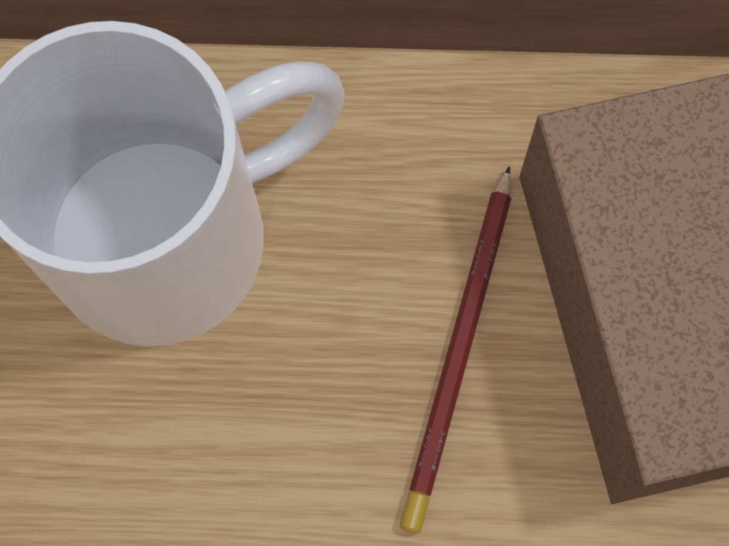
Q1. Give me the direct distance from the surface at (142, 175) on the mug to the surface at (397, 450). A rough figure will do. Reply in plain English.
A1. It comes to 13 cm.

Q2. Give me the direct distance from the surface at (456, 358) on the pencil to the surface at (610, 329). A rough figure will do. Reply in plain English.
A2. 6 cm or so.

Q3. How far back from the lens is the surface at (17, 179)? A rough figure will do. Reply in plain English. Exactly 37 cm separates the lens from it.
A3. It's 37 cm.

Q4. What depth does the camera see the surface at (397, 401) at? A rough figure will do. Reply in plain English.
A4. 40 cm from the camera.

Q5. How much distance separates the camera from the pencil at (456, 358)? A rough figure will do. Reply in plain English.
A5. That's 40 cm.

